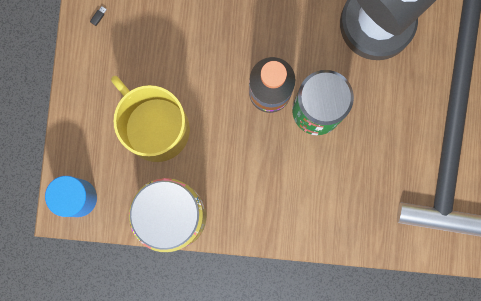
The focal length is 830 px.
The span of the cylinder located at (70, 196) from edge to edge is 49 millimeters.
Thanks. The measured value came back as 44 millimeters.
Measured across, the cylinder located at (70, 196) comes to 44 millimeters.
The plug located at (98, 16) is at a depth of 997 millimeters.
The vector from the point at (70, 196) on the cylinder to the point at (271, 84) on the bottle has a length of 252 millimeters.
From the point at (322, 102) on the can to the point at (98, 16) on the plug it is 302 millimeters.
